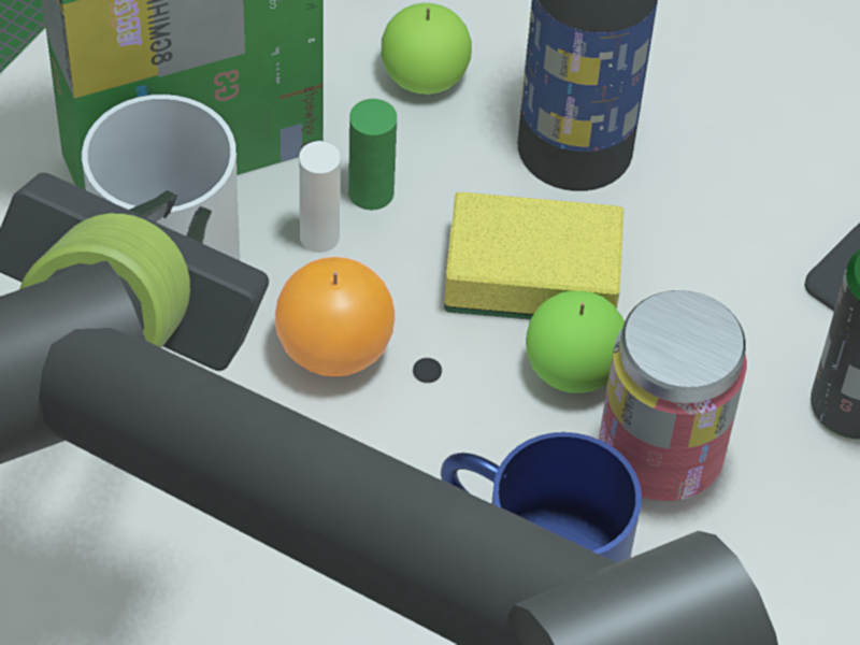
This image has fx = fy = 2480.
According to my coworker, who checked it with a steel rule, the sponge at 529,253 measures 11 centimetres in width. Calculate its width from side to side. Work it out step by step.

True size = 11.0 cm (given)
No estimate is needed, so the answer is 11.0 cm.
